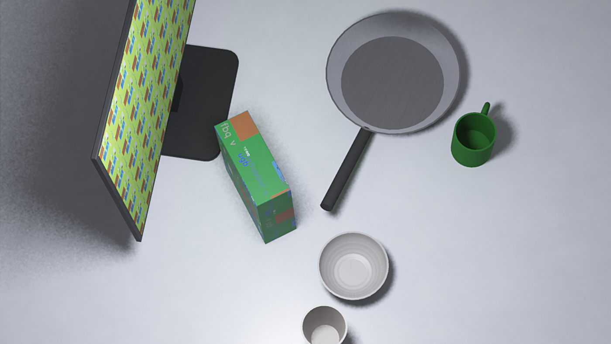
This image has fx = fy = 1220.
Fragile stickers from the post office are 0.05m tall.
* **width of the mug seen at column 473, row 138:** 0.07m
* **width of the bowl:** 0.12m
